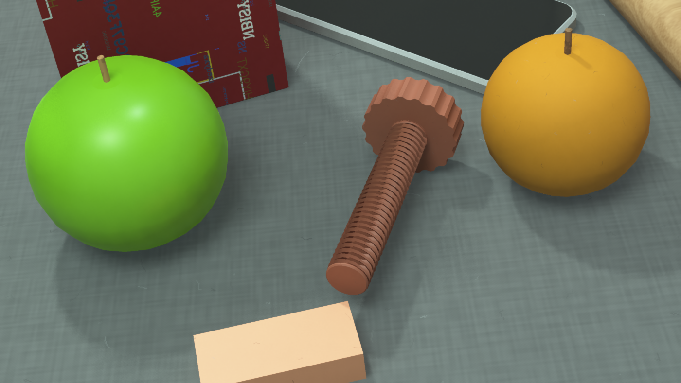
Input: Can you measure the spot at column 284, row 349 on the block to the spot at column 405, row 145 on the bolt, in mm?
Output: around 98mm
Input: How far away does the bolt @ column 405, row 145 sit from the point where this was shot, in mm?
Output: around 440mm
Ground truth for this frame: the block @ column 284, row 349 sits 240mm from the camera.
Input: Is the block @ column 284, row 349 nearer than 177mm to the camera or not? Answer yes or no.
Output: no
